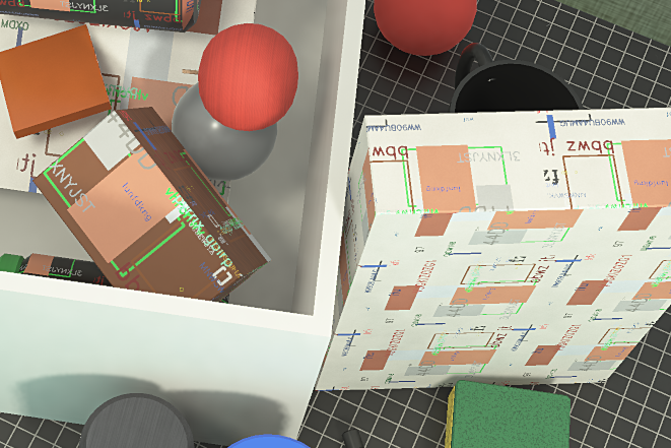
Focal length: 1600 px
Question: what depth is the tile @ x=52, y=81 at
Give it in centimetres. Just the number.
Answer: 101.9

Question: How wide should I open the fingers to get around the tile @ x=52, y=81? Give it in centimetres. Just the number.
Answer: 6.4

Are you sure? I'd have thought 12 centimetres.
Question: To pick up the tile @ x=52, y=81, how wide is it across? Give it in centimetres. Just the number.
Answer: 6.4

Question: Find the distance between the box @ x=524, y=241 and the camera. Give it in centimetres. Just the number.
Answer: 83.6

